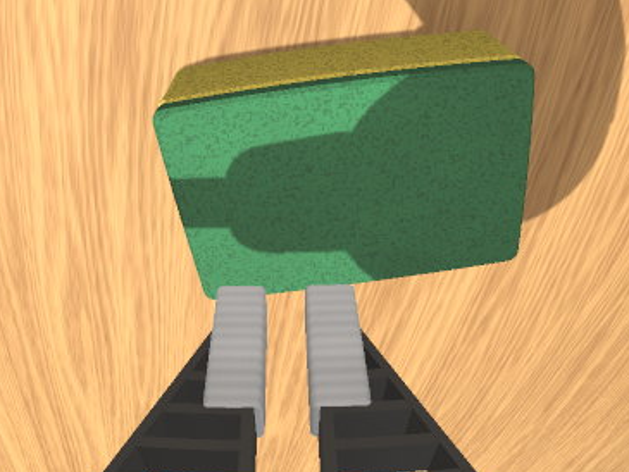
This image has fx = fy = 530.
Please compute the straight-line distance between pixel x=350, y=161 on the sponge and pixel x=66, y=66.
9.2 centimetres
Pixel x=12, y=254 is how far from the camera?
18.4 centimetres
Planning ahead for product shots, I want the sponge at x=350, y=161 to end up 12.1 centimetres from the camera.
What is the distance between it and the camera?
12.9 centimetres
